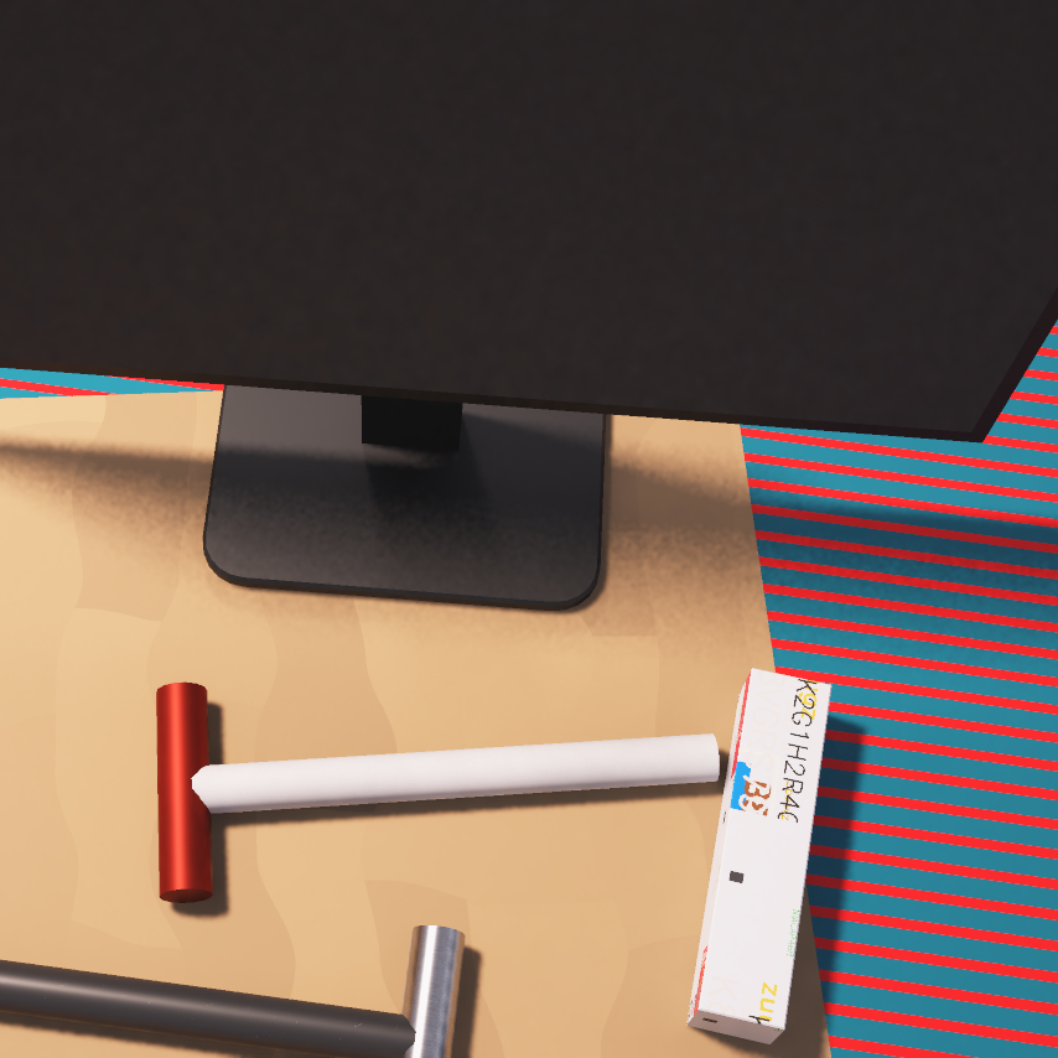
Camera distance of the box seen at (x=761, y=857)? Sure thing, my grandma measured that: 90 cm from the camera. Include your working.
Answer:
Depth ~ 90.0 cm (given)
So the depth is 90.0 cm.
